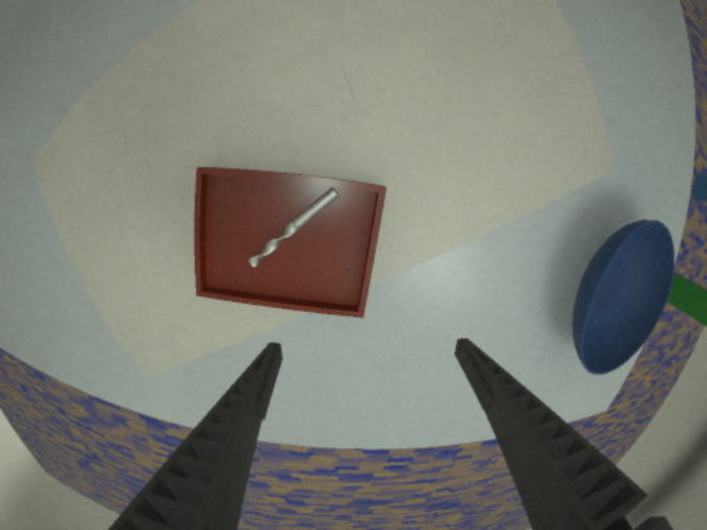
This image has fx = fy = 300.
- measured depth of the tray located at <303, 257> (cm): 20.8
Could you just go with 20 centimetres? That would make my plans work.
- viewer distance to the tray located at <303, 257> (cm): 20.8
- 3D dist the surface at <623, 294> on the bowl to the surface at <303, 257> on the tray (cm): 35.6
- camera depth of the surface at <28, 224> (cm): 18
